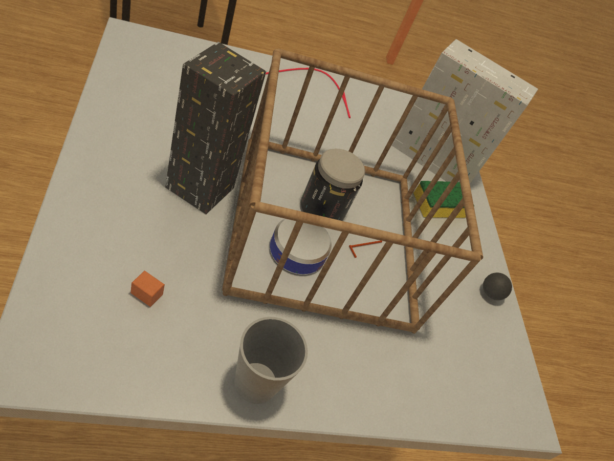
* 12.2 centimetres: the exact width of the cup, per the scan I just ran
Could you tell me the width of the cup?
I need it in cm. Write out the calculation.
Actual span = 12.2 cm (from the question)
No estimate is needed, so the answer is 12.2 cm.
